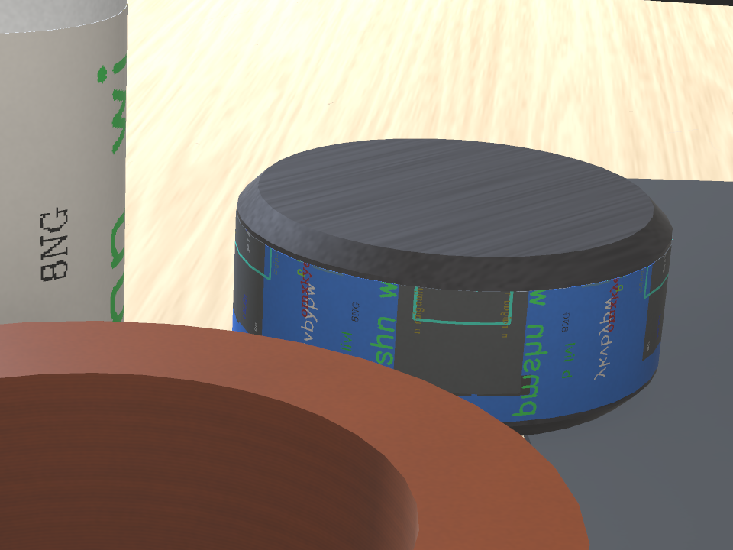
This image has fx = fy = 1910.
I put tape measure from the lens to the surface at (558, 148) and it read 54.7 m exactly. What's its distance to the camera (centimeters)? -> That 54.7 m doesn't fit this picture. I'd estimate 54.7 cm.
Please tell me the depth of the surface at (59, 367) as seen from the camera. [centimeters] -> 25.3 cm
